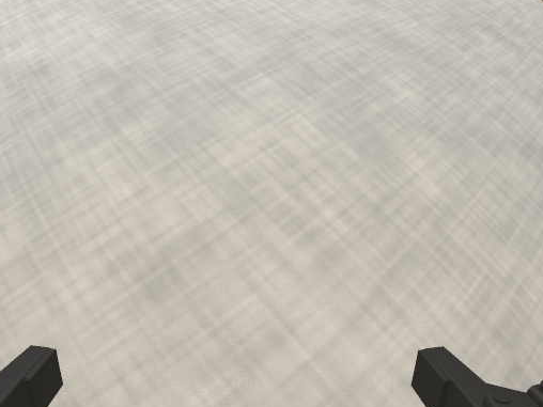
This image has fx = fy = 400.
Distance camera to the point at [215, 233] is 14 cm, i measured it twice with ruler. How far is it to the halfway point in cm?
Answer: 7 cm.
